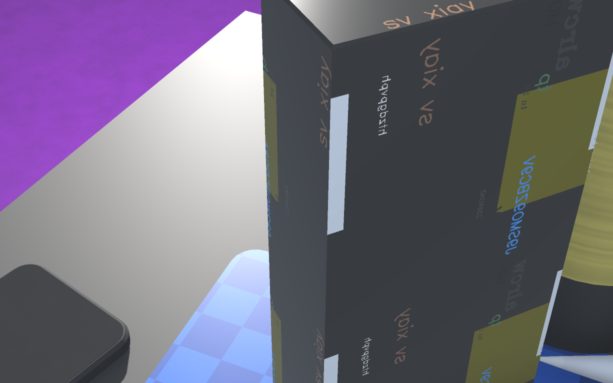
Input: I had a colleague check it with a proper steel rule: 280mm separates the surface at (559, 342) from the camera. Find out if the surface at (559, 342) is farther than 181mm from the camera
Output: Yes
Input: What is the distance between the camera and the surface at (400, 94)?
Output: 164mm
